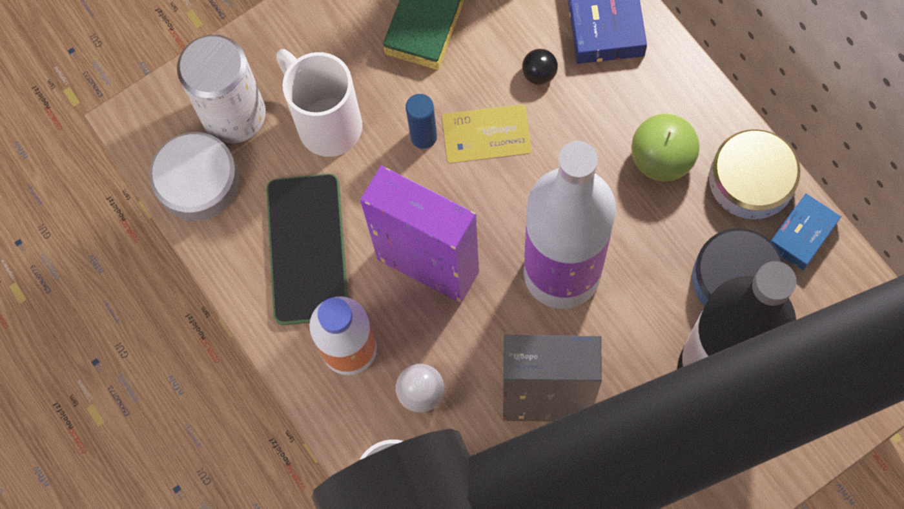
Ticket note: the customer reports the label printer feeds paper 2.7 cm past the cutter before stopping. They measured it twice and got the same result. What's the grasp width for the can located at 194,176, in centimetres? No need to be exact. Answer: 8 cm
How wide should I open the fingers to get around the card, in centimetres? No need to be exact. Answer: 5 cm
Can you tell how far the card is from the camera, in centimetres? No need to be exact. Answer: 141 cm
